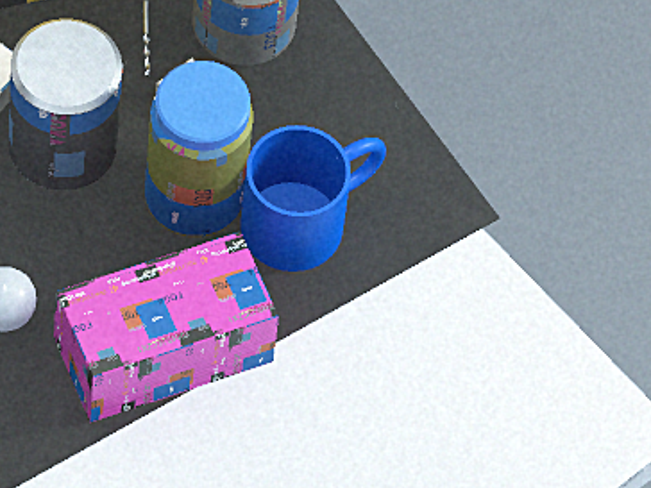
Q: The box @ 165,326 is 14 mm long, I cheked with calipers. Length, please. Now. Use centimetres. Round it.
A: Roughly 14 cm. The 14 mm figure must have the wrong number or unit.
